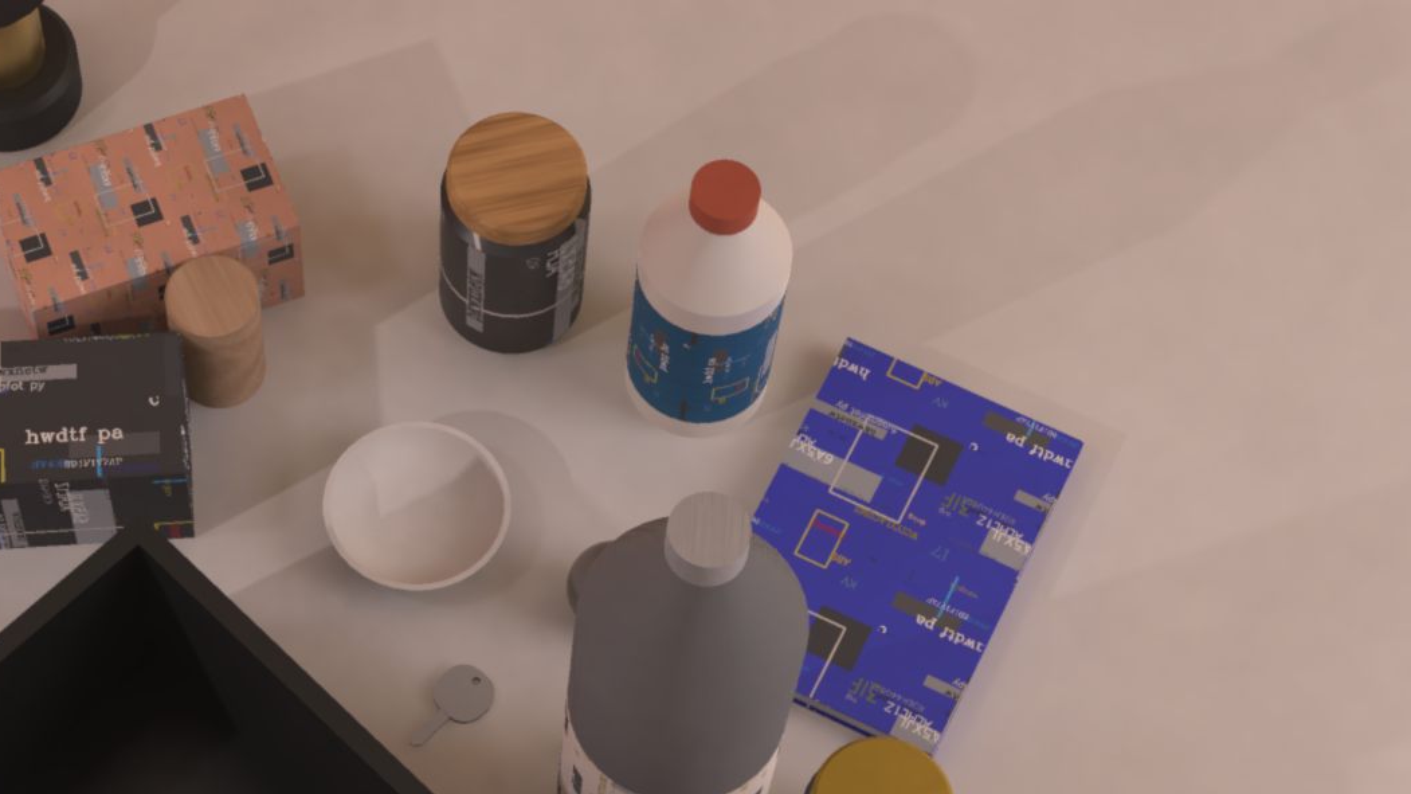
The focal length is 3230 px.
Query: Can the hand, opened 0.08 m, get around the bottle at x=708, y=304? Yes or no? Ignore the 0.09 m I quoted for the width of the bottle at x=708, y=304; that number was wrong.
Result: yes
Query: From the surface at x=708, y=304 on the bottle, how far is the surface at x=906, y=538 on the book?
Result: 0.16 m
